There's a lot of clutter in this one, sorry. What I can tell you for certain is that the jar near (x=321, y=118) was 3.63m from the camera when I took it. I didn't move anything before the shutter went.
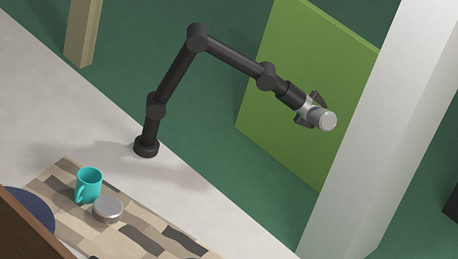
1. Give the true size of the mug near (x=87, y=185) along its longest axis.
~0.14m.
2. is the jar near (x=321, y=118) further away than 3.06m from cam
Yes.
